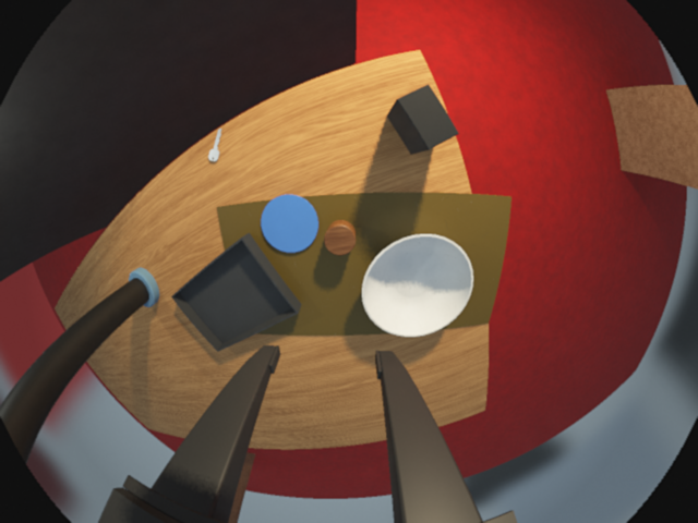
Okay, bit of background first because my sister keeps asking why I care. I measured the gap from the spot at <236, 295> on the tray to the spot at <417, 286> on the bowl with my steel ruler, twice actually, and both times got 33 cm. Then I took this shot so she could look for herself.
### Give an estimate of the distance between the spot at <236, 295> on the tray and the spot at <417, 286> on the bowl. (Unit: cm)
33 cm

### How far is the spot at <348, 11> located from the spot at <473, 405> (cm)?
It comes to 117.5 cm.

